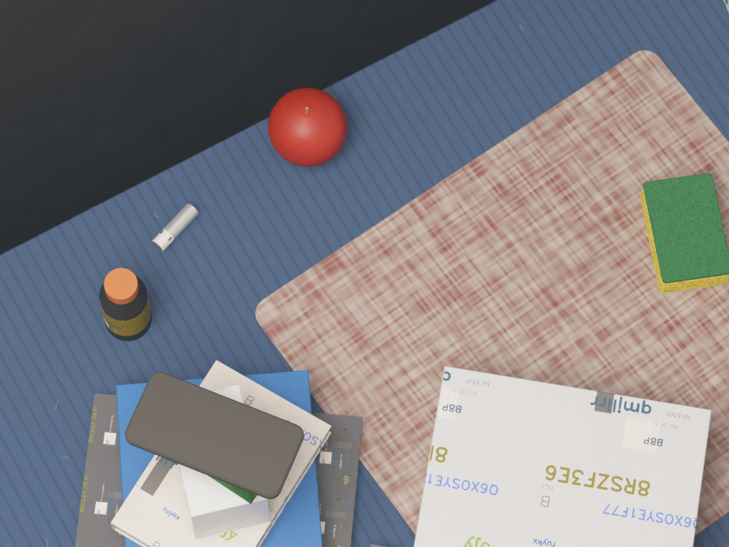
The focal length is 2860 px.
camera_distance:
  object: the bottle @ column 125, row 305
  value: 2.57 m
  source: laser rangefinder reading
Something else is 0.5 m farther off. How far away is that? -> 3.07 m.
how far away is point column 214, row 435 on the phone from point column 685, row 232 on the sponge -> 0.51 m.
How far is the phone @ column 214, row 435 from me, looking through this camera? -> 2.41 m.
